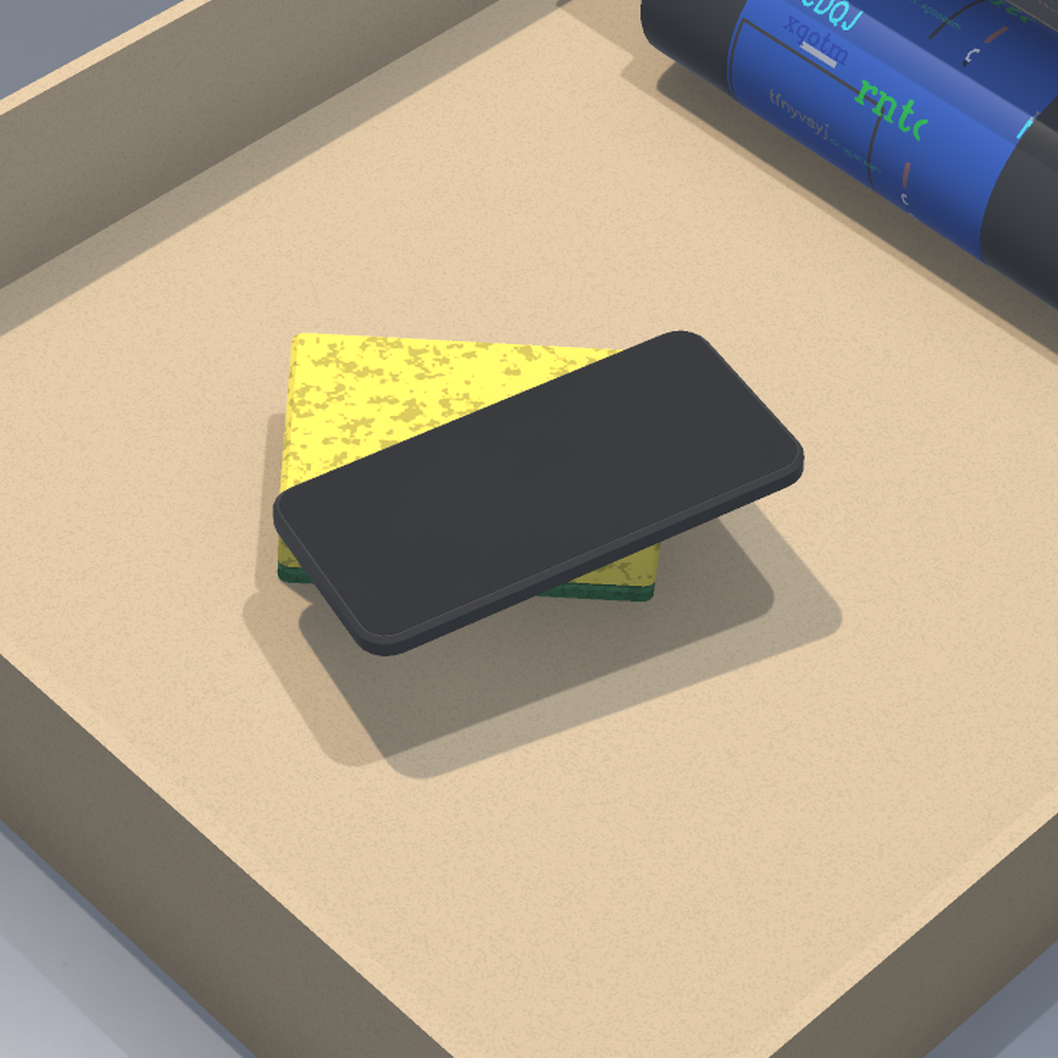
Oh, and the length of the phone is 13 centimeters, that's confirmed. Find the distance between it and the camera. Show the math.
True span = 13.0 cm, as given
Opposite edges: (314, 583), (756, 394)
Span in the image = √((756 - 314)² + (583 - 394)²) = 481 px
Focal length ≈ 3420 px
Depth = focal length × true span / span in the image = 3420 × 13.0 / 481 = 92.4 cm
